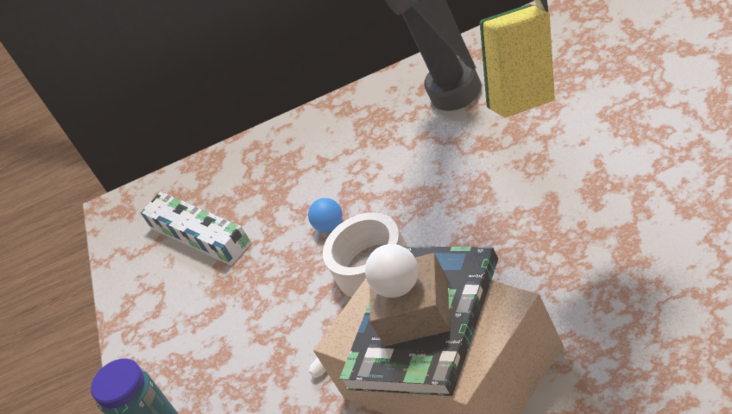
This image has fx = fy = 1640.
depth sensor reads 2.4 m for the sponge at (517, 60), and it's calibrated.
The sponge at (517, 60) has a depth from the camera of 2.4 m.
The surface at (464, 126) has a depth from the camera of 2.9 m.
